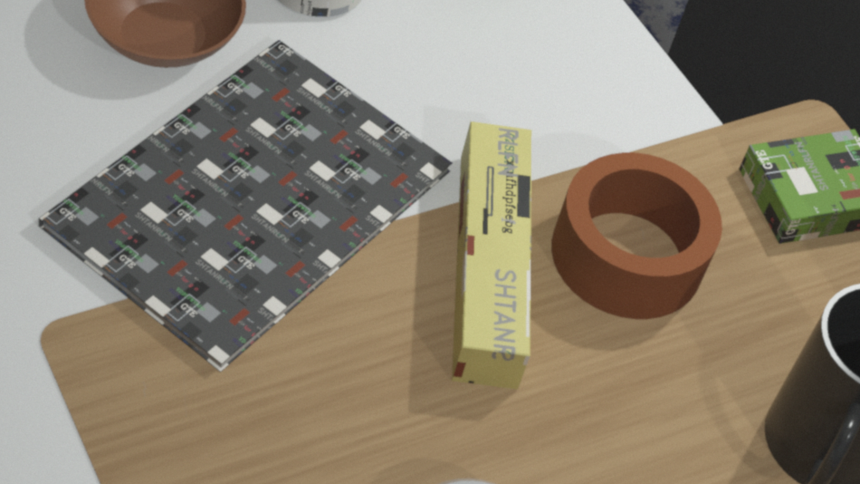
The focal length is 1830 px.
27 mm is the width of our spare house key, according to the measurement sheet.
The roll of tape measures 103 mm across.
